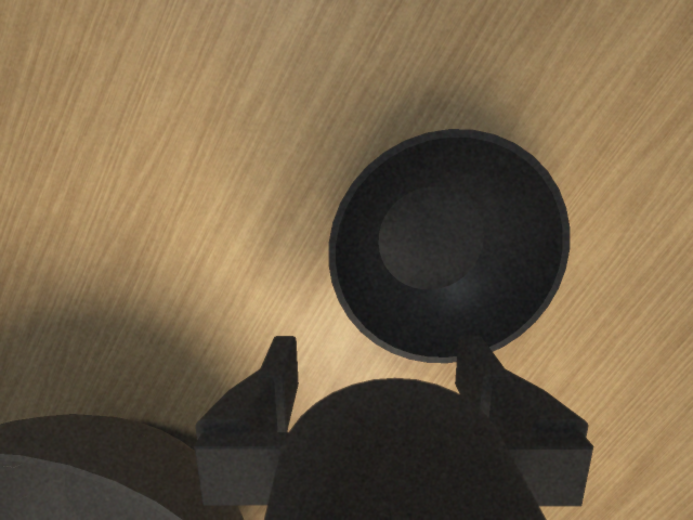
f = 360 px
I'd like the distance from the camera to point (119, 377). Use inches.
8.2 in.
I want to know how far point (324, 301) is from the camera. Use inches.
7.7 in.
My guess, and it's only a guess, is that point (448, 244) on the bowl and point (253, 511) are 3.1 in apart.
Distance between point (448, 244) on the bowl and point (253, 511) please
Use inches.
8.3 in.
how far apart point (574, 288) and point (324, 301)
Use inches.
5.3 in.
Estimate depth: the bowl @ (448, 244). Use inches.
7.2 in.
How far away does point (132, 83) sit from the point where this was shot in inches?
6.6 in.
